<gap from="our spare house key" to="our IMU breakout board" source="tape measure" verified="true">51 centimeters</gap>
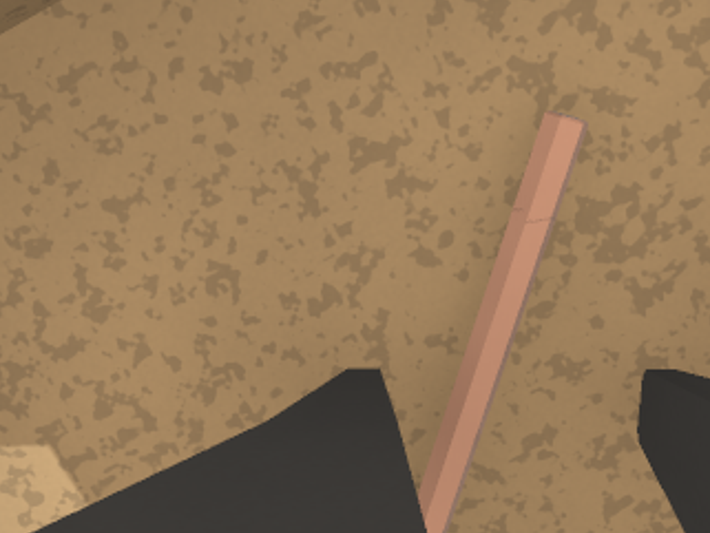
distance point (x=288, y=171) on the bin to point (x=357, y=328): 2.3 centimeters
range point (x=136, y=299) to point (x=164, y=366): 1 centimeter
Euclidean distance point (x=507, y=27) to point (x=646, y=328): 4.4 centimeters
